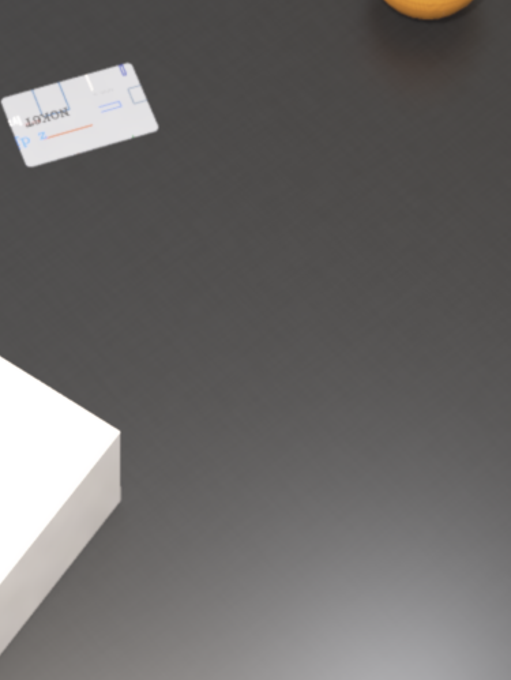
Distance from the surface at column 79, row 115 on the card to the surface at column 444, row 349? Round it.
0.3 meters

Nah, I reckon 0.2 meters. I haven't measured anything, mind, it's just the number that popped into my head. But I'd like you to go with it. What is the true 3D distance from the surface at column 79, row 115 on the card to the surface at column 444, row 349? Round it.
0.3 meters

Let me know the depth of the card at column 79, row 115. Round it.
1.6 meters

